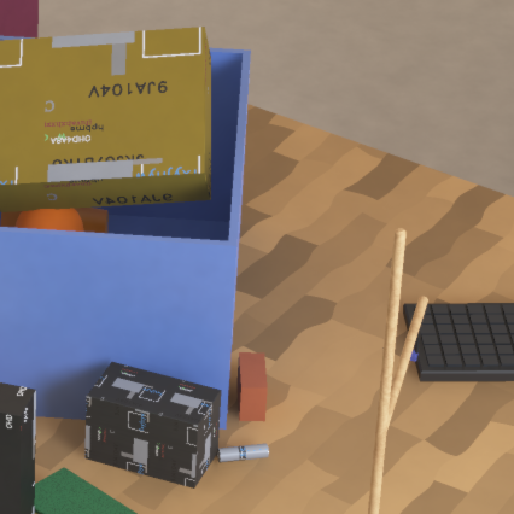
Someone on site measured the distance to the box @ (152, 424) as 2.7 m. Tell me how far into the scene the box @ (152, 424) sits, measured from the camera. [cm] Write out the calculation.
Distance from the camera = 270.0 cm (from the question)
No estimate is needed, so the answer is 270.0 cm.
